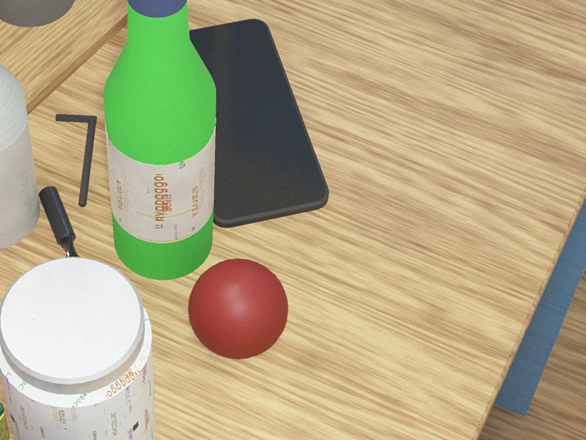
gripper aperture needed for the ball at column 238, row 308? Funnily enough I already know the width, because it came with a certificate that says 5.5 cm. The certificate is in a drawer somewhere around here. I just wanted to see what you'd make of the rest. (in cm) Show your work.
True span = 5.5 cm, as given
There's nothing to calculate: the width is 5.5 cm.
